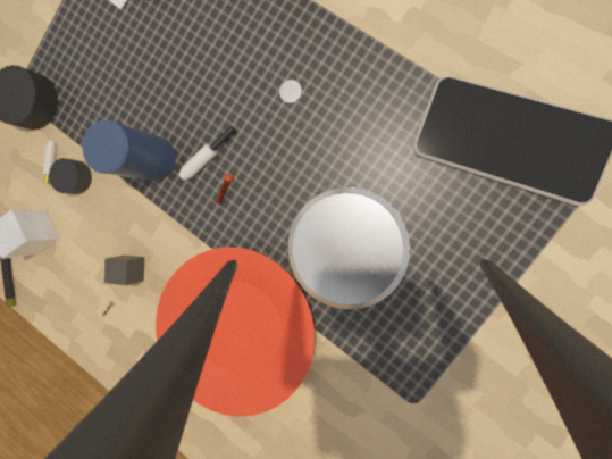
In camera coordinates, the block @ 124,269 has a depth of 0.34 m.
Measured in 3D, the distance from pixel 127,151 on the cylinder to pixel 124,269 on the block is 0.12 m.
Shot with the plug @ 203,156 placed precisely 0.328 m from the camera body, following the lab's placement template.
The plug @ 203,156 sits 0.328 m from the camera.
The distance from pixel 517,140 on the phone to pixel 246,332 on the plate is 0.294 m.
